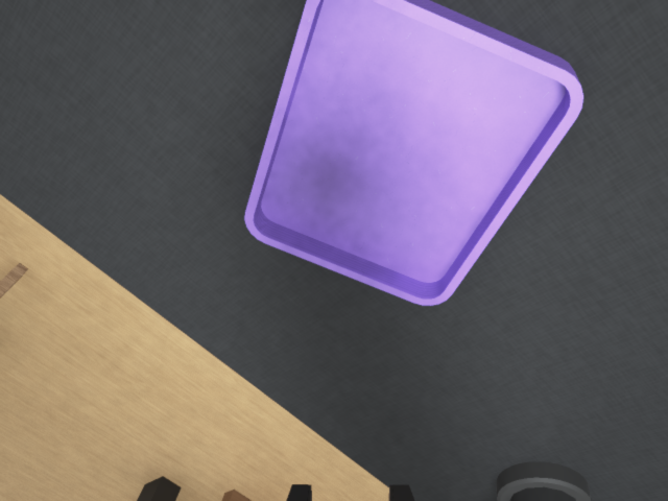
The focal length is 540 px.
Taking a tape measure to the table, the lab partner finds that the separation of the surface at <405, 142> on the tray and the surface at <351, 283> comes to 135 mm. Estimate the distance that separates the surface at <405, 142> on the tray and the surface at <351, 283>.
135 mm.

